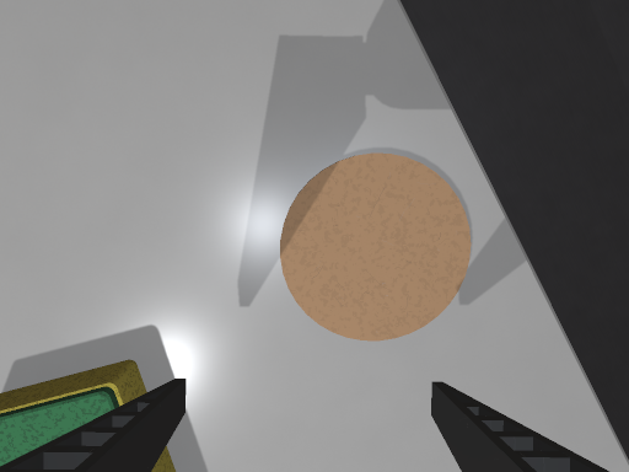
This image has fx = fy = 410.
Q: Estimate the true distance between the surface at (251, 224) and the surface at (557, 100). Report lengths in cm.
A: 111.8 cm
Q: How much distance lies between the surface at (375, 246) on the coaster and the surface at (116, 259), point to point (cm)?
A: 12.4 cm
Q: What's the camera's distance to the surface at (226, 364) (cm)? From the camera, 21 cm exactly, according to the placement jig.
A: 21 cm
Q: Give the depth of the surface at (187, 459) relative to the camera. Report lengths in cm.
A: 21.8 cm
